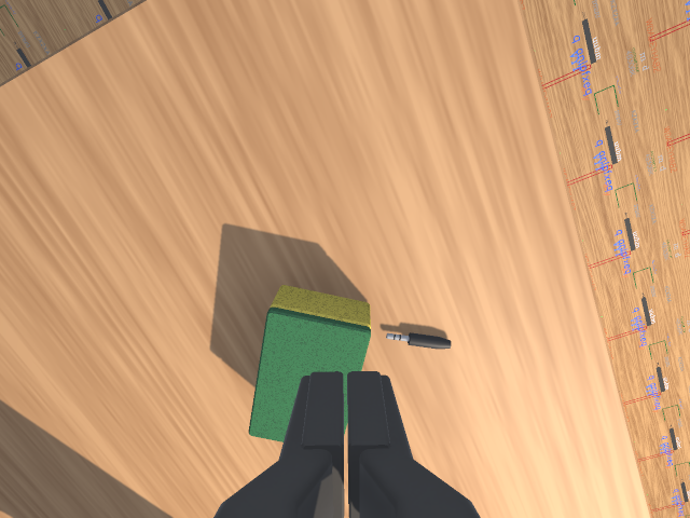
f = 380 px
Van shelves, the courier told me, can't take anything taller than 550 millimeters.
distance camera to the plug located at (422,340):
233 millimeters.
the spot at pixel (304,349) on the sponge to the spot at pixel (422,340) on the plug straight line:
74 millimeters.
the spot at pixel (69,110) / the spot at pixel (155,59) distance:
56 millimeters.
